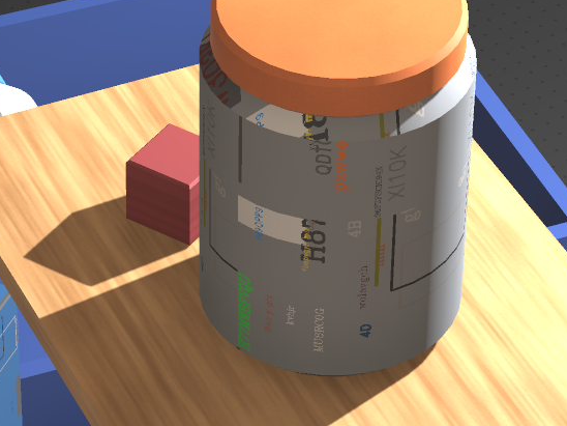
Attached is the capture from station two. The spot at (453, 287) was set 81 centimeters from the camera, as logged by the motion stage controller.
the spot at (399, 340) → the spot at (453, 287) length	2 centimeters.
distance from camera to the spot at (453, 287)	81 centimeters.
